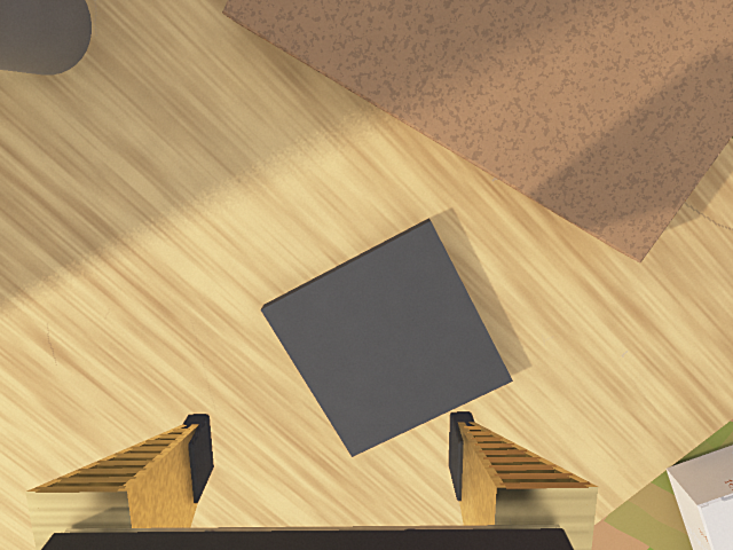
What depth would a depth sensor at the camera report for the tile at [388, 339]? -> 23.4 centimeters
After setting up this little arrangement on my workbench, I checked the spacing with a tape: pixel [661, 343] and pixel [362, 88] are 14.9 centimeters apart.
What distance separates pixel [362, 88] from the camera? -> 17.6 centimeters
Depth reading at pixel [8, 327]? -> 22 centimeters
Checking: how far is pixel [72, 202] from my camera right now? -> 20.7 centimeters
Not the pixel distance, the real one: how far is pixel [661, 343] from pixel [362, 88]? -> 14.9 centimeters
